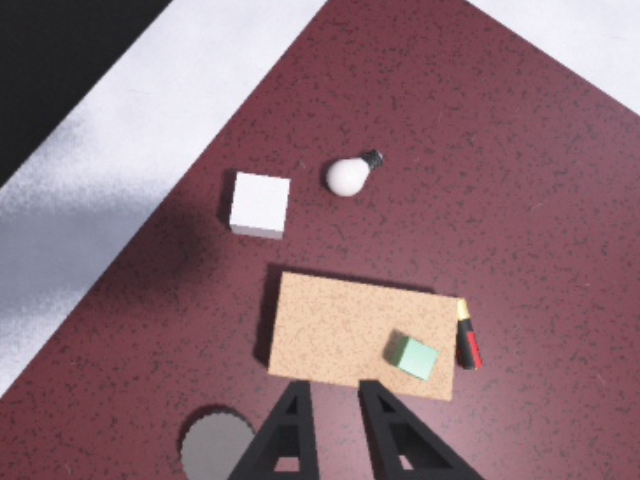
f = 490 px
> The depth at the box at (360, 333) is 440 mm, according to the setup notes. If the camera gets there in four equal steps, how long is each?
110 mm
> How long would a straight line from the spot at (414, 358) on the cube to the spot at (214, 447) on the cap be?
roughly 191 mm
